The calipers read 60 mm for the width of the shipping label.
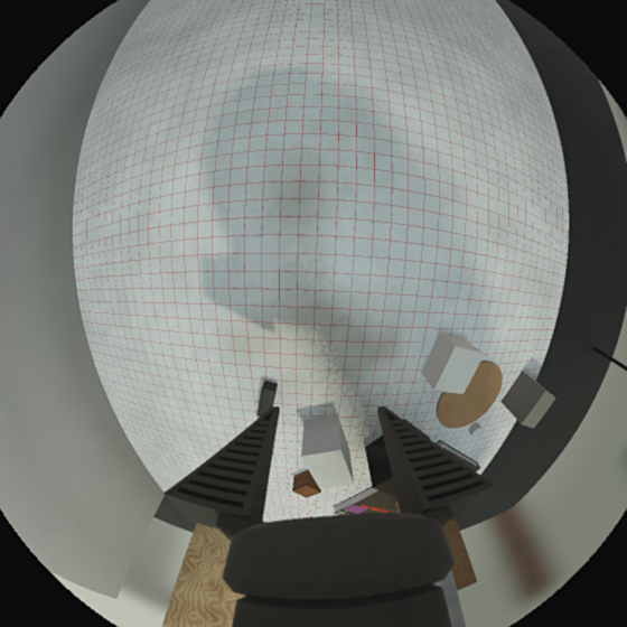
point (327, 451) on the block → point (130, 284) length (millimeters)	252
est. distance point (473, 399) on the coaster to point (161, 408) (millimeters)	381
